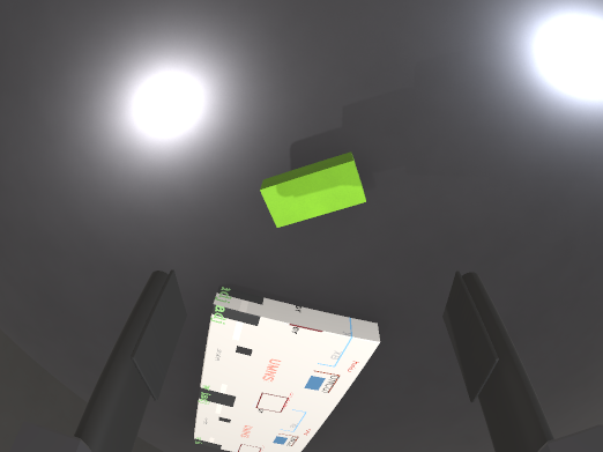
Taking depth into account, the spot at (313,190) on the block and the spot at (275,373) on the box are 6.2 inches apart.
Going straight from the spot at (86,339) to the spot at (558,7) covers 17.9 inches.
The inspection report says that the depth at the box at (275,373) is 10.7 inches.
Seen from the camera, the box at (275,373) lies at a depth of 10.7 inches.
